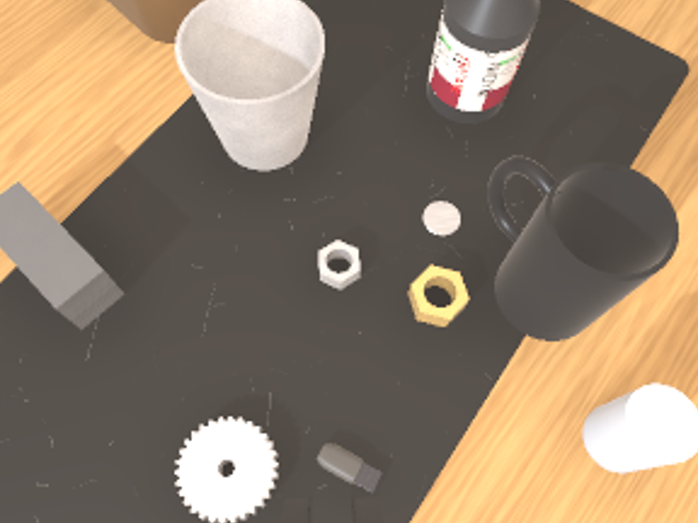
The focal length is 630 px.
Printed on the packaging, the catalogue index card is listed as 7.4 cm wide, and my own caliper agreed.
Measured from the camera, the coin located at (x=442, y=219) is 42.6 cm away.
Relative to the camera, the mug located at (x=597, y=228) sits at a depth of 37.5 cm.
